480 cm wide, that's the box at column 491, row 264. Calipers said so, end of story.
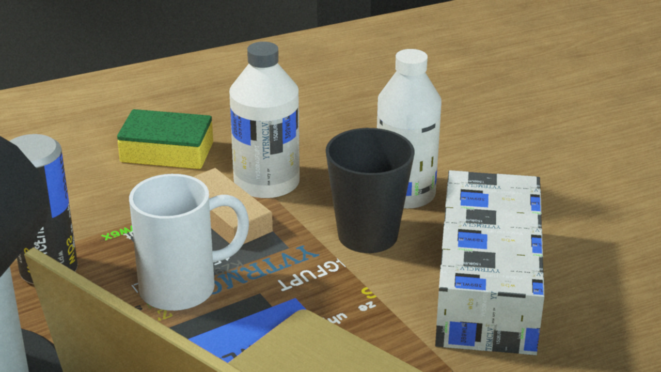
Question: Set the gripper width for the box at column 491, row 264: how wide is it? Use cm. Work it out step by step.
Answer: 480 cm can't be right, so I'll go by the picture.
Depth ≈ 102.3 cm
Endpoints: (441, 258), (542, 266)
Apparent span = √((542 - 441)² + (266 - 258)²) = 101 px
Focal length ≈ 1200 px
Physical span = depth × apparent span / focal length = 102.3 × 101 / 1200 = 8.6 cm
